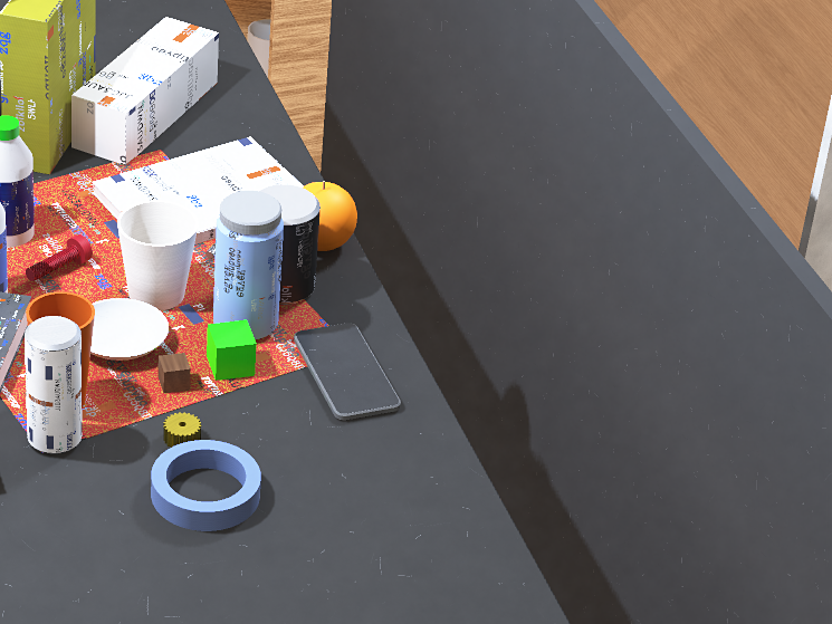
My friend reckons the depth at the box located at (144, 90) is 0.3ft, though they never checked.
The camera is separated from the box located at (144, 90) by 8.7ft.
